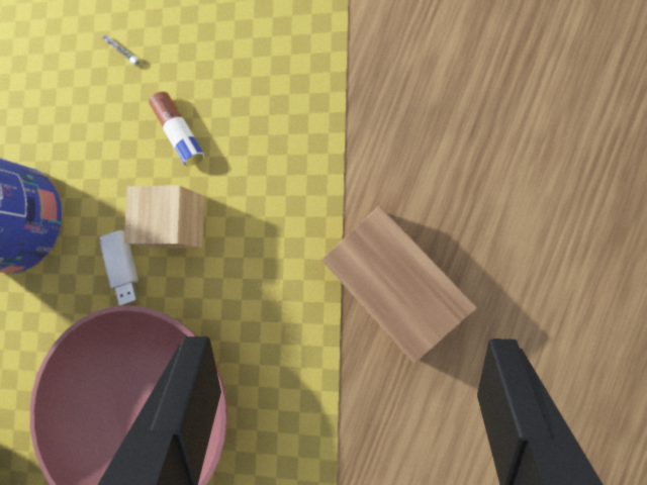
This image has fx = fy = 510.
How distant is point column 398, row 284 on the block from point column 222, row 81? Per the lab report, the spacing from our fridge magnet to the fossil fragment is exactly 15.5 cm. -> 17.6 cm
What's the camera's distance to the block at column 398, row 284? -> 27.9 cm
